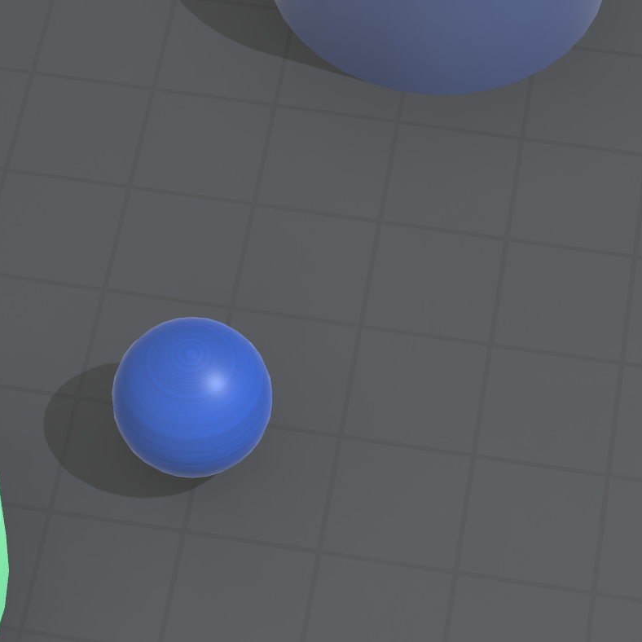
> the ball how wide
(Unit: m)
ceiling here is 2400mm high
0.039 meters
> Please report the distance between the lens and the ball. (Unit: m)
0.702 meters
